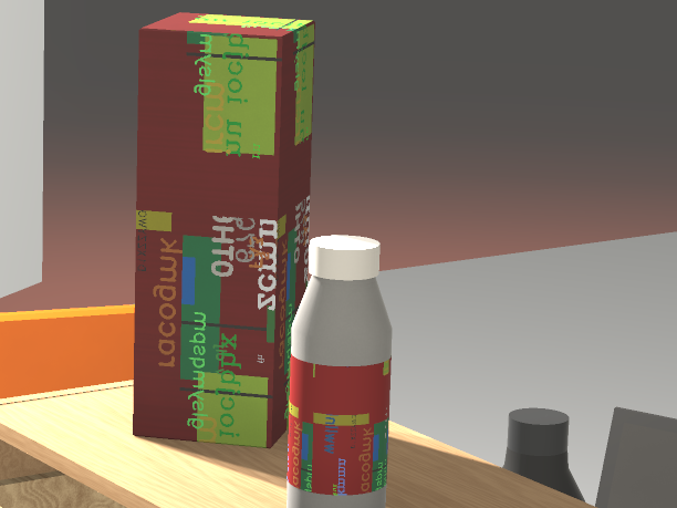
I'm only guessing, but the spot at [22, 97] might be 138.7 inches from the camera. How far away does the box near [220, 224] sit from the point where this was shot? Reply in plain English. 46.5 inches, roughly.
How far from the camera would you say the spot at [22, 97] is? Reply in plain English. Looks like 251 inches.
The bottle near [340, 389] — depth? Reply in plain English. Approximately 42.3 inches.
